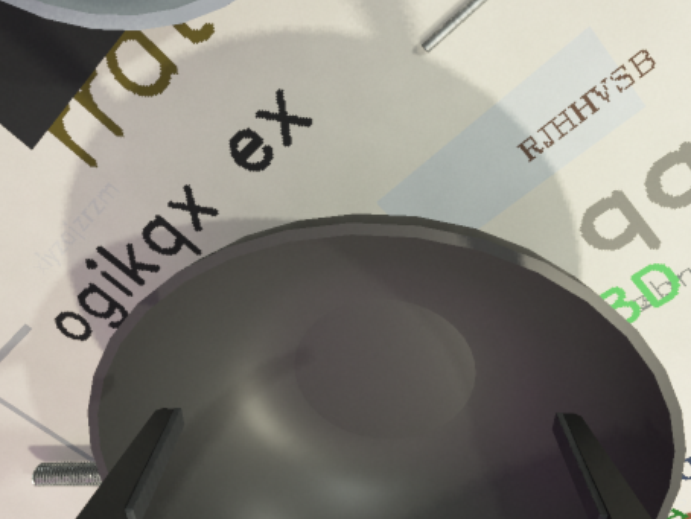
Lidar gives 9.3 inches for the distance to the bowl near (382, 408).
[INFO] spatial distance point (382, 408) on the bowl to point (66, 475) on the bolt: 6.8 inches
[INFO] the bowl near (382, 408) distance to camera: 9.3 inches
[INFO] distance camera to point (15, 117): 7.4 inches
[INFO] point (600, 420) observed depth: 7.5 inches
